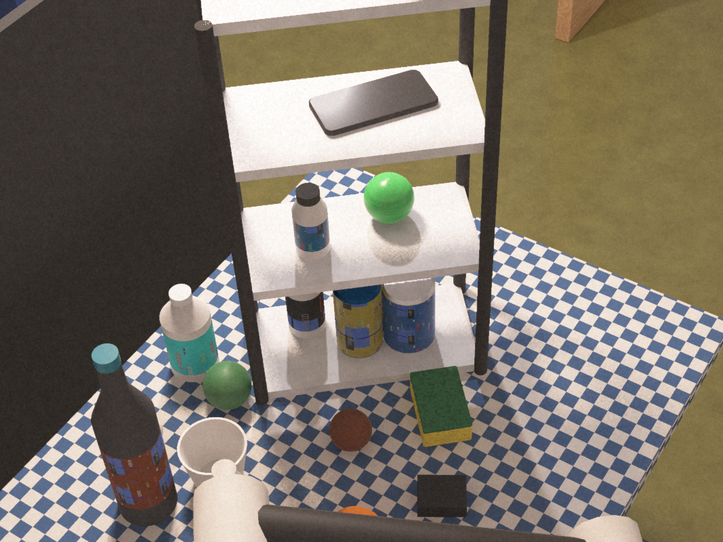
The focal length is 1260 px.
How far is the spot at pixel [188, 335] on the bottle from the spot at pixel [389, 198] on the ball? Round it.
0.3 meters
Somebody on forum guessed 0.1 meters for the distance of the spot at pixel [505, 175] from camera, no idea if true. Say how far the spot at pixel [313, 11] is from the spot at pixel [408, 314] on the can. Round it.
0.5 meters
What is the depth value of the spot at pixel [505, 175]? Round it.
3 meters
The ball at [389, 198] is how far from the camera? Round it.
1.6 meters
